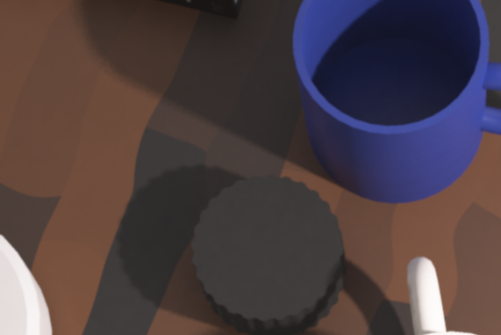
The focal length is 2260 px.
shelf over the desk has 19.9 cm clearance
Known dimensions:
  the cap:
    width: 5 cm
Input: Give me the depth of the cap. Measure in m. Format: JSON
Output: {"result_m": 0.754}
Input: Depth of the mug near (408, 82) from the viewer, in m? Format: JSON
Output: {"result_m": 0.794}
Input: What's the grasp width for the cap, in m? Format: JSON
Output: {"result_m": 0.05}
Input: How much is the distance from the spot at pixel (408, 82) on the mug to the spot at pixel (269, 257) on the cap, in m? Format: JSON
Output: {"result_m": 0.087}
